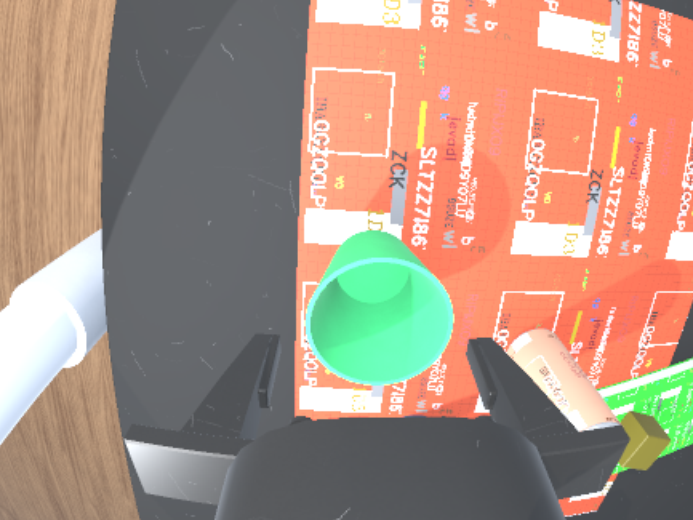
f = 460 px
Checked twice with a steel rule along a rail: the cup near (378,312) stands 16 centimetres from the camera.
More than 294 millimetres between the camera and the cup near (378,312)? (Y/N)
N
